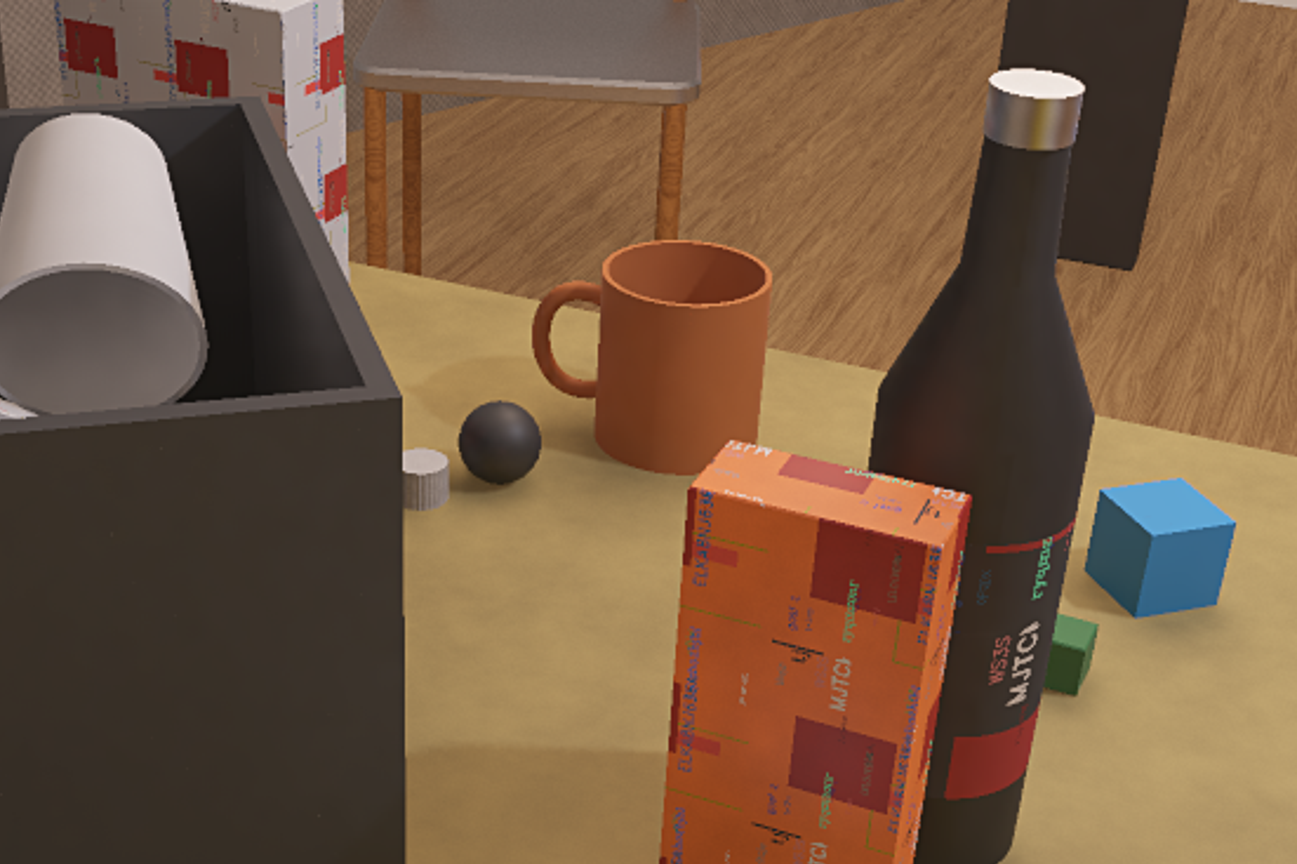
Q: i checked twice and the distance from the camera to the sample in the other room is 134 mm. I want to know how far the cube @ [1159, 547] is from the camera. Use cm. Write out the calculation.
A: True size ≈ 6.2 cm
Edge pixels: (1091, 535), (1224, 561)
Size in pixels = √((1224 - 1091)² + (561 - 535)²) = 136 px
Focal length ≈ 1970 px
Depth = focal length · true size / size in pixels = 1970 · 6.2 / 136 = 89.8 cm
